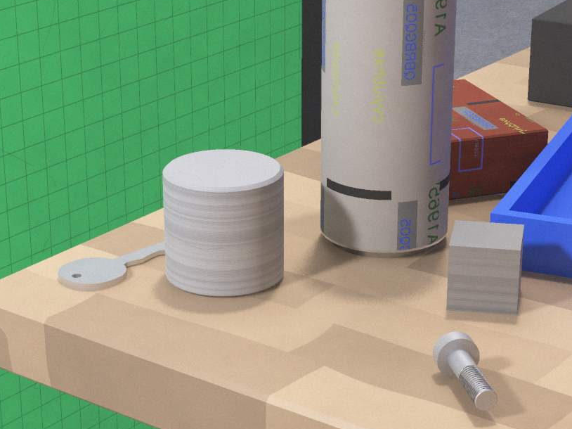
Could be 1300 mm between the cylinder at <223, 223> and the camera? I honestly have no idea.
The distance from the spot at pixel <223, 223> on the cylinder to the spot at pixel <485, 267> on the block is 99 mm.
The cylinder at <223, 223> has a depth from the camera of 614 mm.
